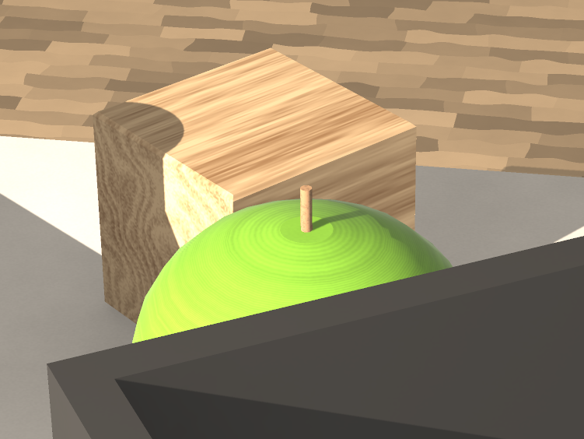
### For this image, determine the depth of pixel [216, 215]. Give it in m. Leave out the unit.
0.543

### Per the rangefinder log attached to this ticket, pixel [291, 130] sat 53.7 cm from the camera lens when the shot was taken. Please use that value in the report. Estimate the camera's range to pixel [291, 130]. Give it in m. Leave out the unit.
0.537

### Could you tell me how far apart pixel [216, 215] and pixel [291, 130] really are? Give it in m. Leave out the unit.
0.032

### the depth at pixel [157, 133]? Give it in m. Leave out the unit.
0.537

